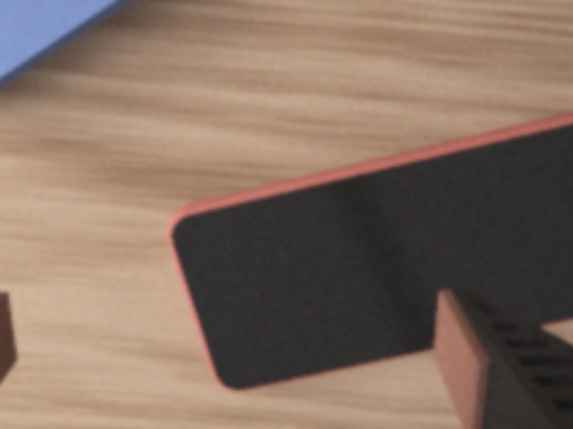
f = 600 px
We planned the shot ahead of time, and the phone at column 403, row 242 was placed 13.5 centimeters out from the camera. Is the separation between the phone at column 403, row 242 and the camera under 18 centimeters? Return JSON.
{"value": true}

